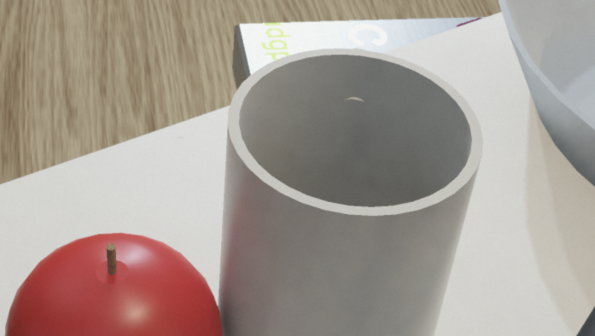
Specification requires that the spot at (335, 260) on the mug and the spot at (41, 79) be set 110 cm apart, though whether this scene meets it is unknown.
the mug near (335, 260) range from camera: 28 cm
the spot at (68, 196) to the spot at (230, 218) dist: 13 cm
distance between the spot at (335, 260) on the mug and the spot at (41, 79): 144 cm
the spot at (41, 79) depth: 166 cm
